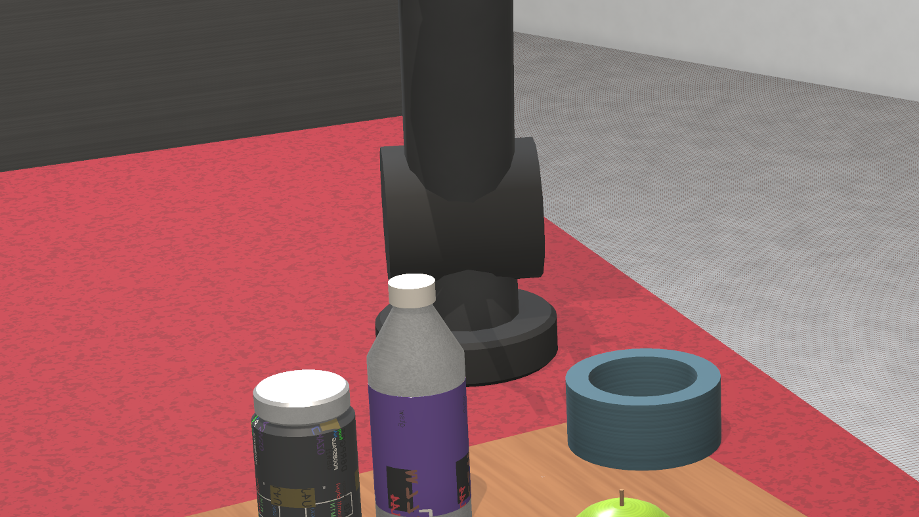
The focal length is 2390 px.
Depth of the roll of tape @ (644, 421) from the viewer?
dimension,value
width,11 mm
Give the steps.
11 mm can't be right, so I'll go by the picture.
True size ~ 10.6 cm
Edge pixels: (566, 411), (721, 407)
Size in pixels = sqrt((721 - 566)**2 + (411 - 407)**2) = 155 px
Distance from the camera = focal length * true size / size in pixels = 2390 * 10.6 / 155 = 163.4 cm
